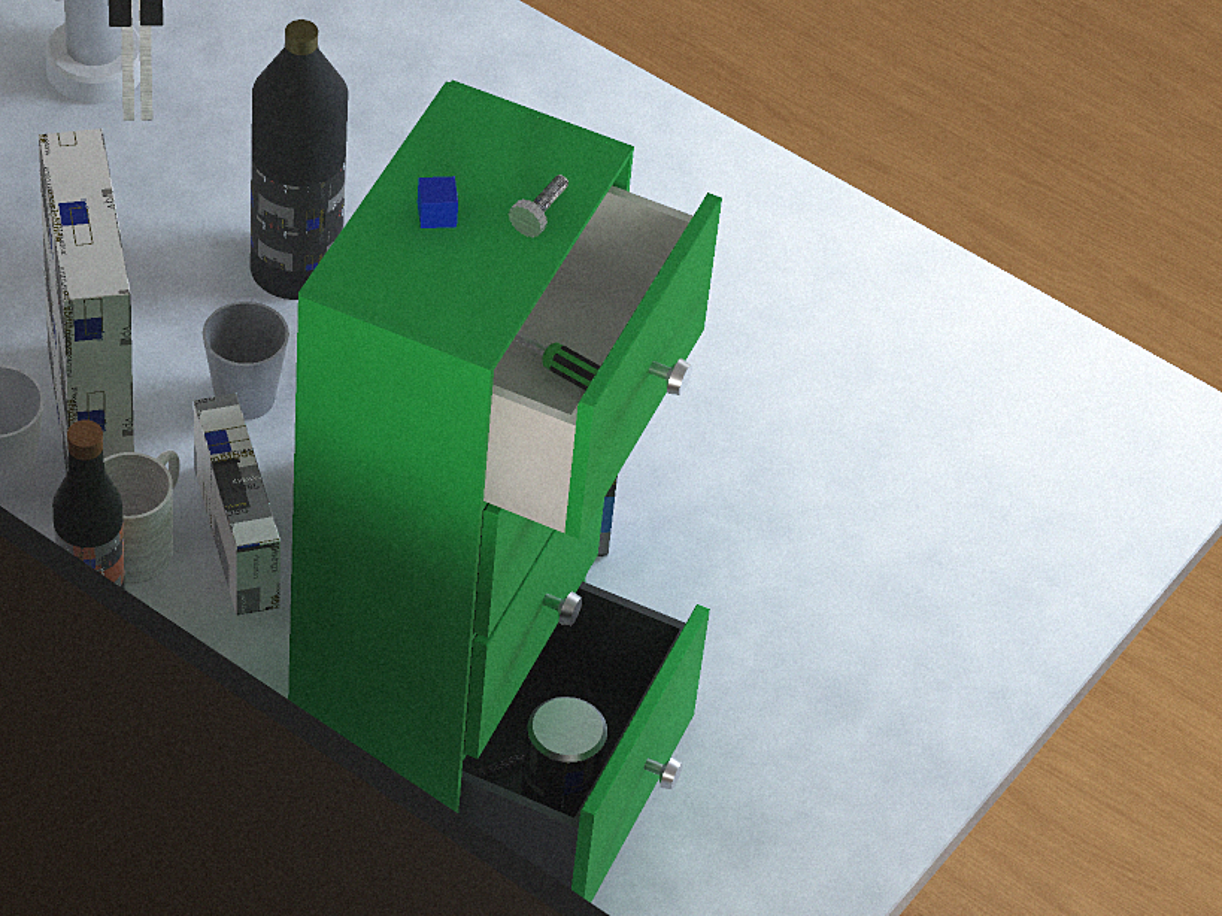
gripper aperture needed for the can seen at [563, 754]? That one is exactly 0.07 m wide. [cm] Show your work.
Physical size = 7.0 cm (from the question)
So the width is 7.0 cm.
